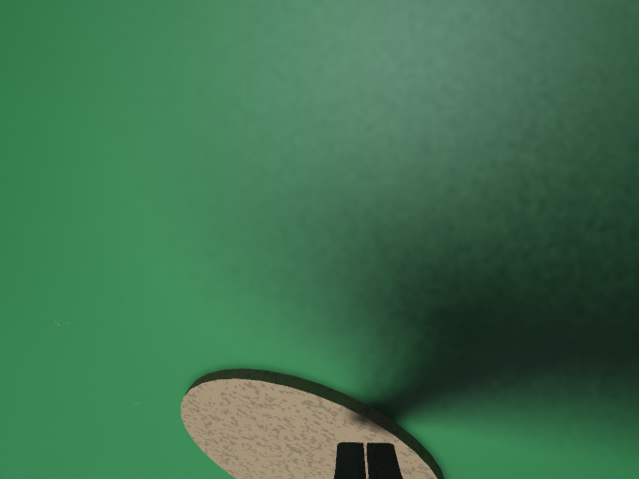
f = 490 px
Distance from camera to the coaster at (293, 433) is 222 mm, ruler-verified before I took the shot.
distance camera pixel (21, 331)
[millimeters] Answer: That's 263 mm.
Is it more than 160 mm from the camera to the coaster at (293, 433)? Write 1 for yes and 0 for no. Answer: 1
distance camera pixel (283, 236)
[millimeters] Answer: The camera is 149 mm from pixel (283, 236).
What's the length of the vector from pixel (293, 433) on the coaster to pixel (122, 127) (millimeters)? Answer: 152 mm
